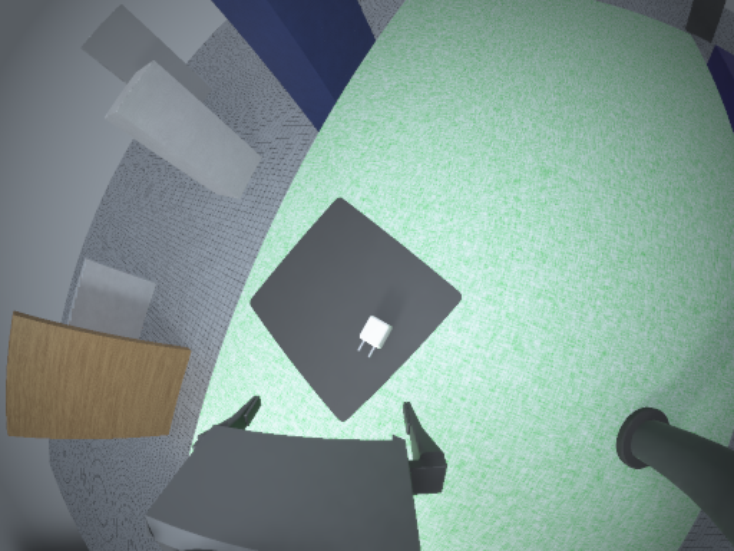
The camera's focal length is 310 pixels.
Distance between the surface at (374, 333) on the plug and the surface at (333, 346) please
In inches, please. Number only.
3.3

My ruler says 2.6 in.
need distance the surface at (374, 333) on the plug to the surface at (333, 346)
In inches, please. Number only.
2.6

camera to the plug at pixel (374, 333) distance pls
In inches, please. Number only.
13.5

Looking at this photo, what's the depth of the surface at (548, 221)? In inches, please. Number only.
12.7

